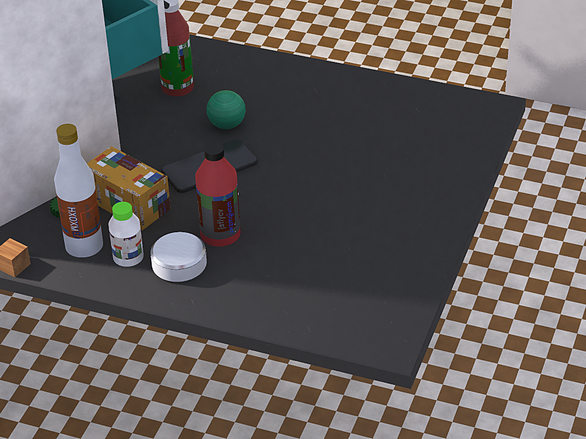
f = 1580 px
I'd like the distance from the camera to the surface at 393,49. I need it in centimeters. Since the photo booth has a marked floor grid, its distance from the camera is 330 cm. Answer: 330 cm
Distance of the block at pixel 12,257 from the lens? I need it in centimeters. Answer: ~192 cm
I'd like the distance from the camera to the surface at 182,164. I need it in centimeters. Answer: ~208 cm
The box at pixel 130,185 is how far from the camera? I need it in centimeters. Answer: ~198 cm
